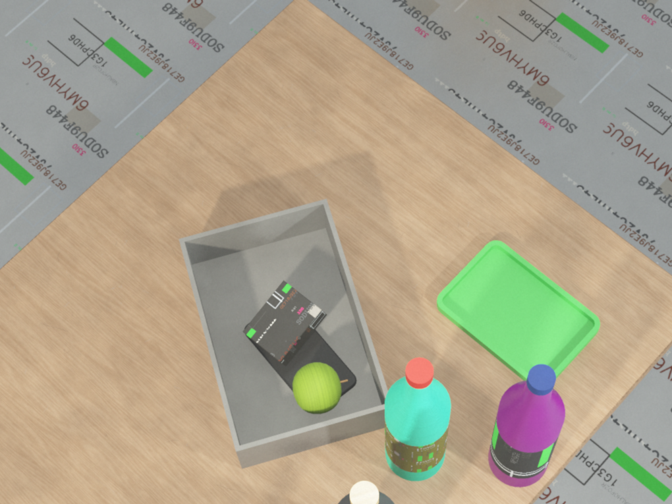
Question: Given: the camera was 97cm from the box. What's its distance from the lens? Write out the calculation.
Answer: Depth ≈ 97.0 cm, as given
There's nothing to calculate: the depth is 97.0 cm.
